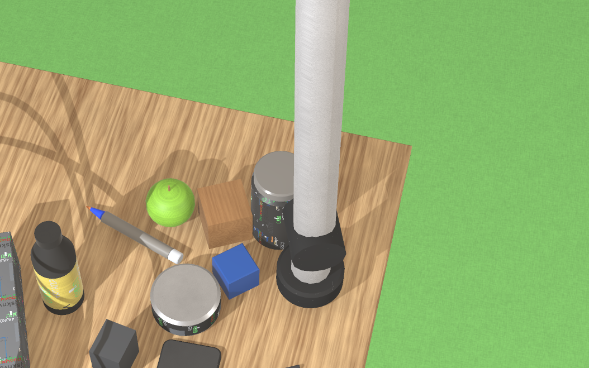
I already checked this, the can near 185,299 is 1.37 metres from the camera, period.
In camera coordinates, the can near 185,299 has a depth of 1.37 metres.
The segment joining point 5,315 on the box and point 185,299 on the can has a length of 0.19 metres.
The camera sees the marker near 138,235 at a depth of 1.43 metres.
